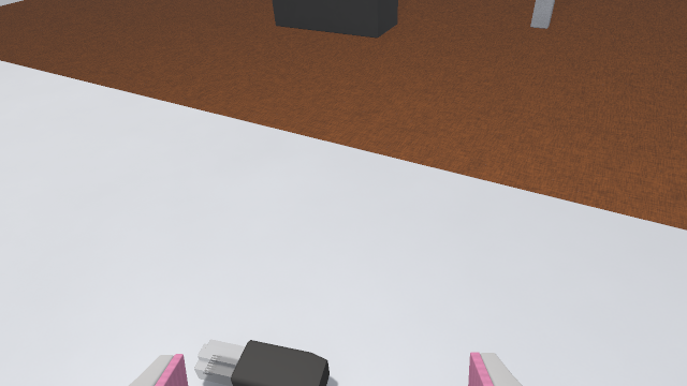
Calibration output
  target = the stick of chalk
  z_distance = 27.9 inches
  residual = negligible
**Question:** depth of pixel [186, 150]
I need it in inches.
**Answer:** approx. 11 inches

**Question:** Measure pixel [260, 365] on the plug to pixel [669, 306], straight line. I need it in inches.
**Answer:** approx. 6.1 inches

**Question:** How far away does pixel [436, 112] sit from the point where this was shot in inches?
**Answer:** approx. 64.3 inches

